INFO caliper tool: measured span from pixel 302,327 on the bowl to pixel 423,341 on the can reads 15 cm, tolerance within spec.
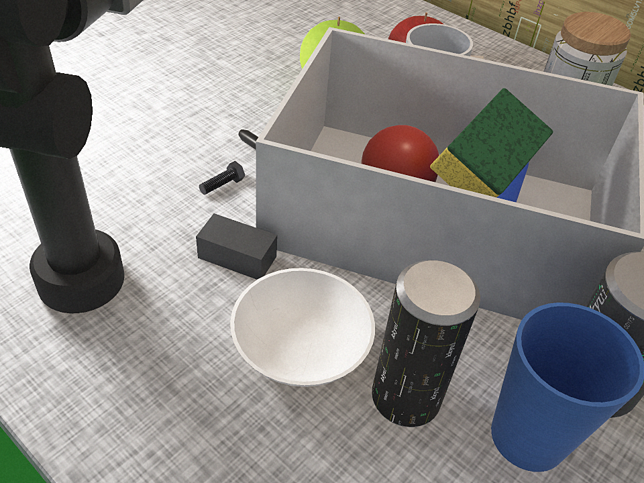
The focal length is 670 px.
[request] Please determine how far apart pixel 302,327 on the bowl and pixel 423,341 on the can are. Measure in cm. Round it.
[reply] 15 cm
